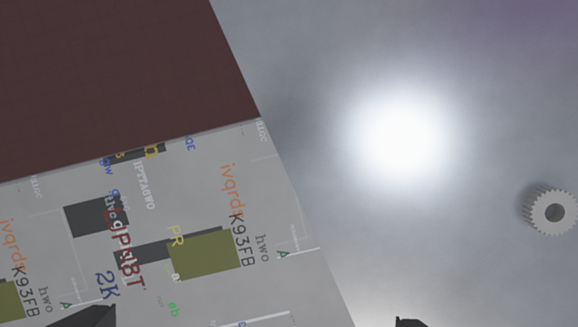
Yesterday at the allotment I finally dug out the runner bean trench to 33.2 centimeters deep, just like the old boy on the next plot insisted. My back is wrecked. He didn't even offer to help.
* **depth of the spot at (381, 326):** 31.8 centimeters.
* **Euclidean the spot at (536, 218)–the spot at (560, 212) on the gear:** 1.8 centimeters.
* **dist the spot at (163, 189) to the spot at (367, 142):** 13.8 centimeters.
